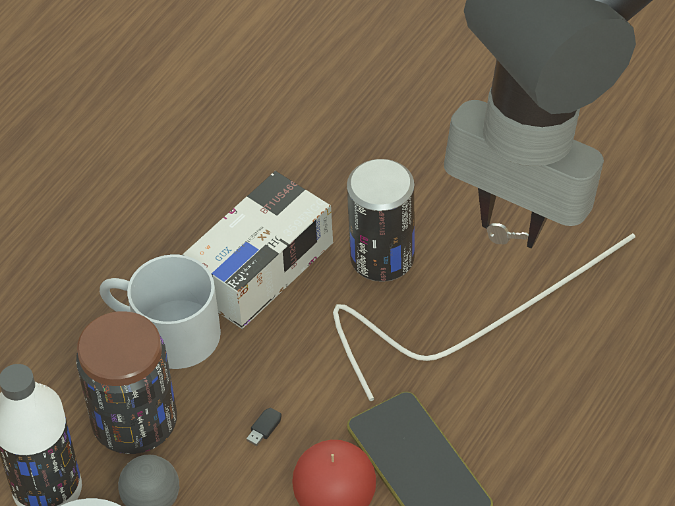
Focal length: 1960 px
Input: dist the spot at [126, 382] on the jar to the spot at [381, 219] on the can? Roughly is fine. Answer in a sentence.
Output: From the spot at [126, 382] on the jar to the spot at [381, 219] on the can it is 0.3 meters.
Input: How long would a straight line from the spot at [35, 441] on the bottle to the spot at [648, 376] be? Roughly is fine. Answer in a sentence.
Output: The direct distance between the spot at [35, 441] on the bottle and the spot at [648, 376] works out to 0.6 meters.
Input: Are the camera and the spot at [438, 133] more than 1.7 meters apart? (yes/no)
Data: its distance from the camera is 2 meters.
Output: Yes.
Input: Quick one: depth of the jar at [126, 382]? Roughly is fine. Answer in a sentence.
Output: Relative to the camera, the jar at [126, 382] sits at a depth of 1.7 meters.
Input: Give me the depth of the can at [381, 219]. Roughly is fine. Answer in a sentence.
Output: The camera is separated from the can at [381, 219] by 1.8 meters.
